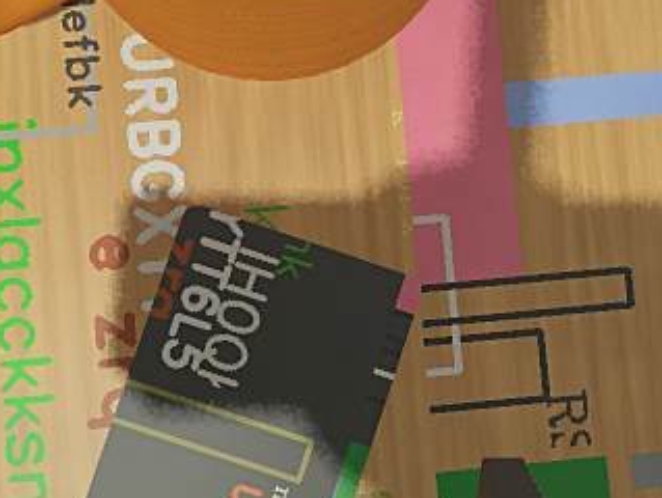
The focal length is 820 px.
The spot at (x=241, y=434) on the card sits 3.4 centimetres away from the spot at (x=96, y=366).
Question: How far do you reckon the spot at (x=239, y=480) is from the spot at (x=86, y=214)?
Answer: I get 6.5 centimetres.

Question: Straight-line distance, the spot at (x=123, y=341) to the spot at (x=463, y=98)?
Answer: I get 9 centimetres.

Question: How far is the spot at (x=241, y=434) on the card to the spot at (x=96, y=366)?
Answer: The answer is 3.4 centimetres.

